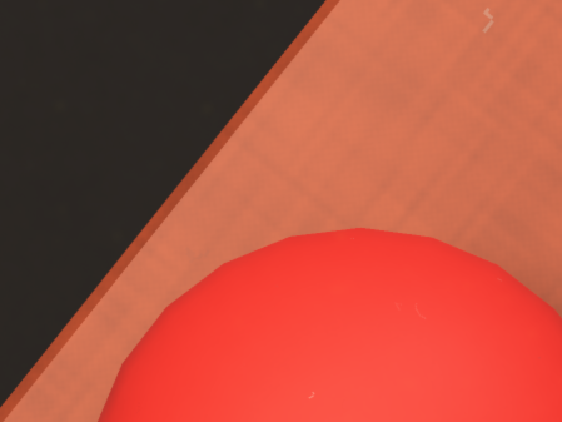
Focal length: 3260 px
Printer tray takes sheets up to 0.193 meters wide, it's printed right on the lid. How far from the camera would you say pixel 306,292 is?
0.461 meters

